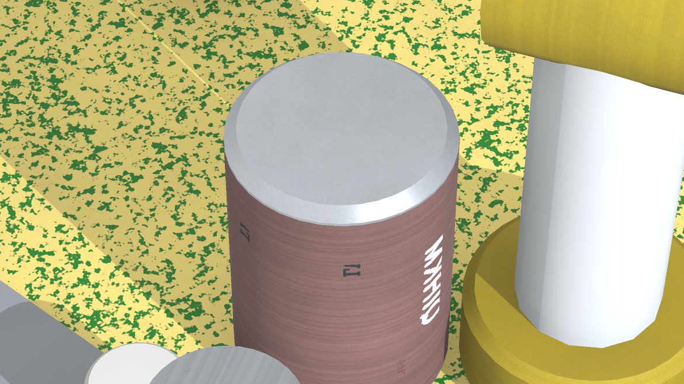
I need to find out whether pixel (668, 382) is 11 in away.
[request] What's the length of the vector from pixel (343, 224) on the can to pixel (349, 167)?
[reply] roughly 0.8 in
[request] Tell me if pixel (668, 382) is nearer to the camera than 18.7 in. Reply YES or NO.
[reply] NO
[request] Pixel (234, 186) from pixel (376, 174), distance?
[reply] roughly 1.8 in
